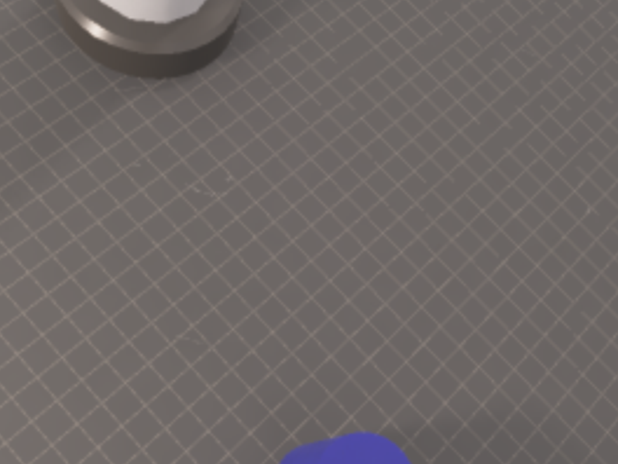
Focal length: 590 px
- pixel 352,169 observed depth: 299 millimeters
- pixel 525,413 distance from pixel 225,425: 137 millimeters
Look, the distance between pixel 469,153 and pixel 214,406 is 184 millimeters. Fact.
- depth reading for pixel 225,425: 230 millimeters
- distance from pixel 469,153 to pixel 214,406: 184 millimeters
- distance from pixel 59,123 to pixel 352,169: 138 millimeters
